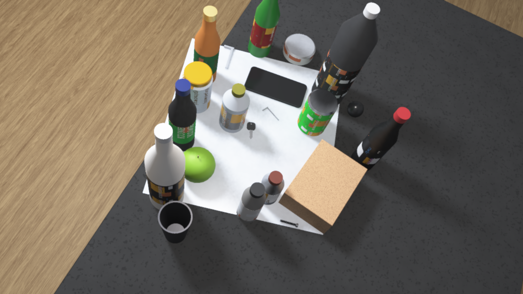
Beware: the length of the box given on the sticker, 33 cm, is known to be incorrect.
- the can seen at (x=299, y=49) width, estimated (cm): 8.2
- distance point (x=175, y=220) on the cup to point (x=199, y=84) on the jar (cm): 30.6
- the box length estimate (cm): 18.2
